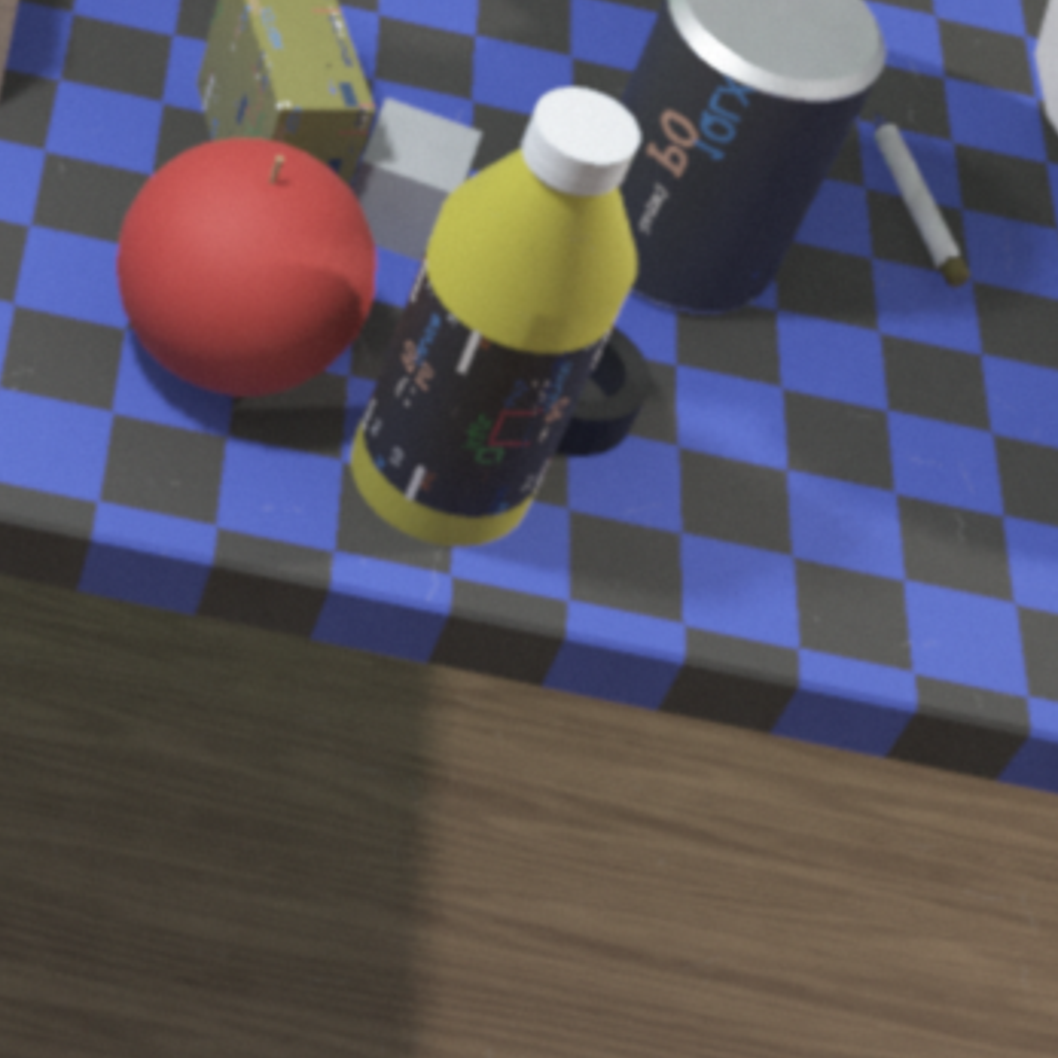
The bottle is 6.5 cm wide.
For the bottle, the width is 6.5 cm.
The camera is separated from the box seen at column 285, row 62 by 103.9 cm.
